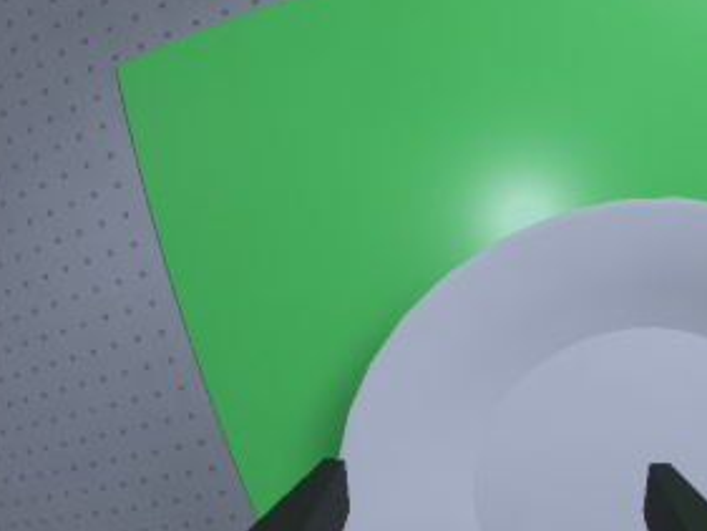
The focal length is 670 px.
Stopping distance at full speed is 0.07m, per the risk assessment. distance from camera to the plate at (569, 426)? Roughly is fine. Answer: About 0.22m
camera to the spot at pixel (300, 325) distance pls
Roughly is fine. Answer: About 0.24m
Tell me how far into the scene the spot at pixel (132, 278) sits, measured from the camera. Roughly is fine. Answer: About 0.96m
